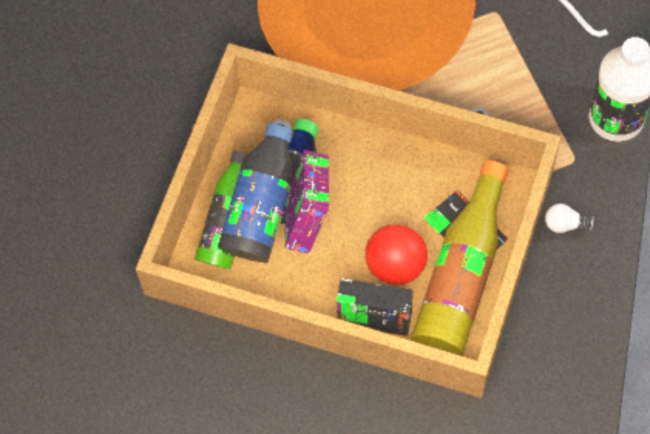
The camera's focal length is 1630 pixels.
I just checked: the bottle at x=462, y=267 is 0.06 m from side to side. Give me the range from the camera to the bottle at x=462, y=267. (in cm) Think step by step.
Physical size ≈ 6.0 cm (given)
Opposite edges: (442, 248), (491, 264)
Size in the image = √((491 − 442)² + (264 − 248)²) = 52 px
Distance = focal length × physical size ÷ size in the image = 1630 × 6.0 ÷ 52 = 188.1 cm
